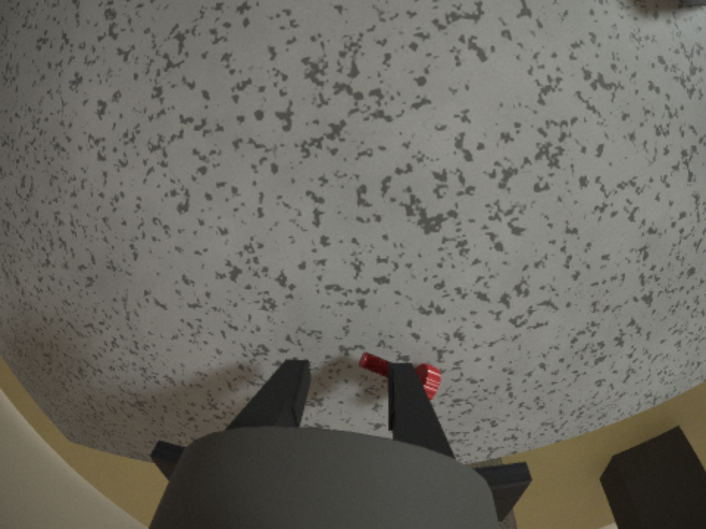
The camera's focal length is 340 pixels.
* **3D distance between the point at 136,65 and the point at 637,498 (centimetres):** 238.8
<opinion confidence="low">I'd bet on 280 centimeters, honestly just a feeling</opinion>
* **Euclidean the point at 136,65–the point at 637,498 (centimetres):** 238.8
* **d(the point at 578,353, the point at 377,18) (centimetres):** 14
